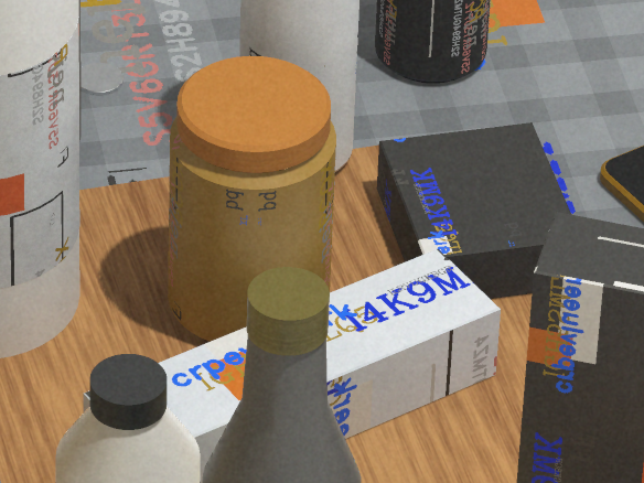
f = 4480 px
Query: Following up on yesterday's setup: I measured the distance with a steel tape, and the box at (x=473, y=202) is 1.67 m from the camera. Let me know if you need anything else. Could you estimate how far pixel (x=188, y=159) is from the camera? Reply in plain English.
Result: The camera is separated from pixel (x=188, y=159) by 1.59 m.
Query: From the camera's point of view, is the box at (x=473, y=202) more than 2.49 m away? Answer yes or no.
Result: no
